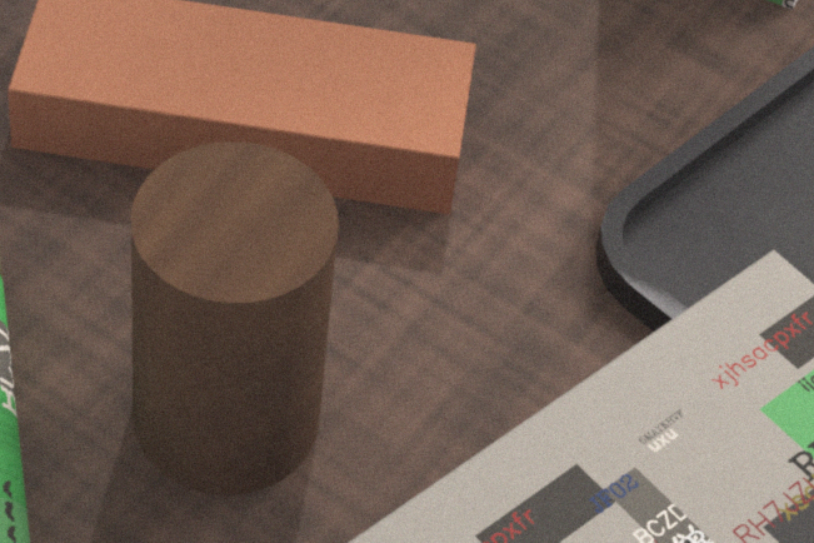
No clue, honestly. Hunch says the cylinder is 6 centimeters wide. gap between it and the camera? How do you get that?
Physical span: about 4.7 cm
Endpoints: (131, 318), (328, 318)
Span in pixels = 328 - 131 = 197 px
Focal length: about 2290 px
Depth = focal length * physical span / span in pixels = 2290 * 4.7 / 197 = 54.6 cm
